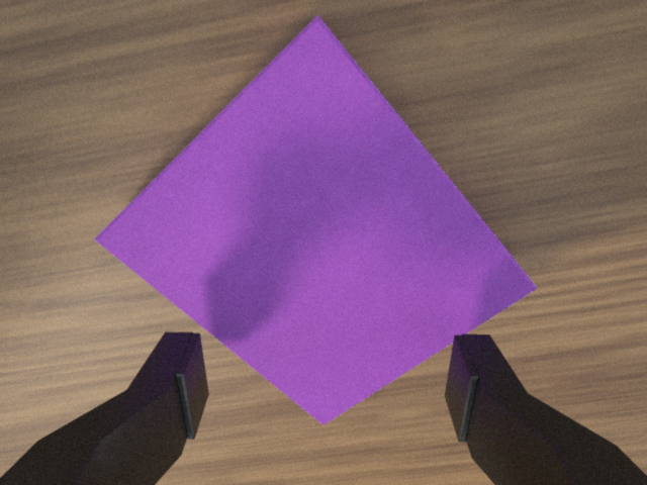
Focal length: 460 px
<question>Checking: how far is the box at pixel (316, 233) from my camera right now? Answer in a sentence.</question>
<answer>In camera coordinates, the box at pixel (316, 233) has a depth of 12.7 cm.</answer>
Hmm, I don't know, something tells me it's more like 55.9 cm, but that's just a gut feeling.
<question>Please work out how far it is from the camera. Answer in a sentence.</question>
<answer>The depth of the box at pixel (316, 233) is 12.7 cm.</answer>
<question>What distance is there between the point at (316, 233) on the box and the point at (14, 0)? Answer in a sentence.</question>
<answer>A string stretched from the point at (316, 233) on the box to the point at (14, 0) would measure 10 cm.</answer>
